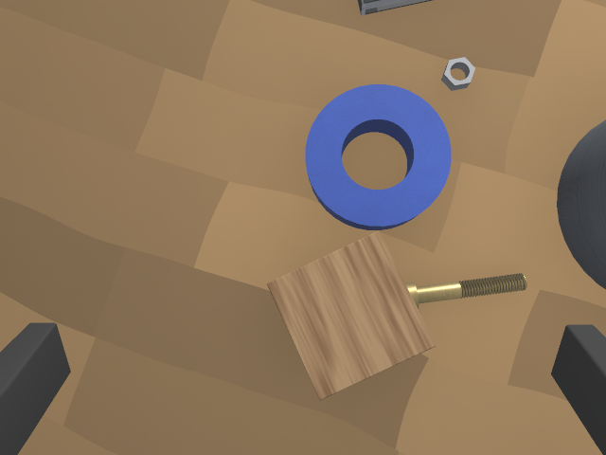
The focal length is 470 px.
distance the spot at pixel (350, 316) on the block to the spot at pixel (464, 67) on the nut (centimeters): 13.5
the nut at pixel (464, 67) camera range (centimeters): 22.4
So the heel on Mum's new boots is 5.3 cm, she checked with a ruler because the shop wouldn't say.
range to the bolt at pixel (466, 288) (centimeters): 20.7
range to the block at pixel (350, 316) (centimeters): 17.3
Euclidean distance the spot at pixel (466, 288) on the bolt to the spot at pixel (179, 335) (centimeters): 13.5
